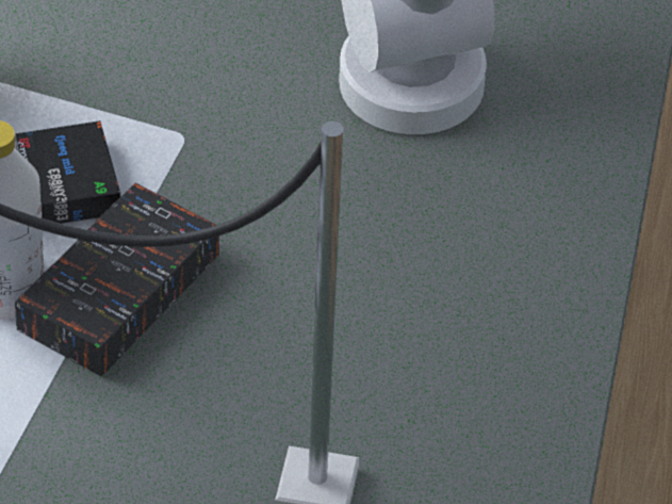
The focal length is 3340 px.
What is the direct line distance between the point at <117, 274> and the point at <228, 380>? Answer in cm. As the crow flies, the point at <117, 274> to the point at <228, 380> is 13 centimeters.
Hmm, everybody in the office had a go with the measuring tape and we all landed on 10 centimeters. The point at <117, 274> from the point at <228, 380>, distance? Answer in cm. As the crow flies, the point at <117, 274> to the point at <228, 380> is 10 centimeters.
